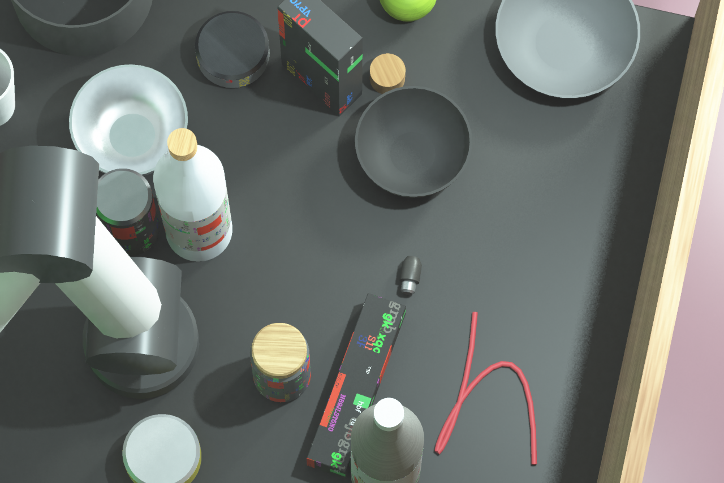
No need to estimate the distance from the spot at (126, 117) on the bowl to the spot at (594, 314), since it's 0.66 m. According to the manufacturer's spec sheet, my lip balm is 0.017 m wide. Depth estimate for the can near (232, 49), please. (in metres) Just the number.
3.33
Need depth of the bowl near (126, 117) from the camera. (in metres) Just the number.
3.34
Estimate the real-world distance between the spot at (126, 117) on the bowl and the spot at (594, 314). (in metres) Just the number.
0.66
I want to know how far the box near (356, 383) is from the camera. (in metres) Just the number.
3.2
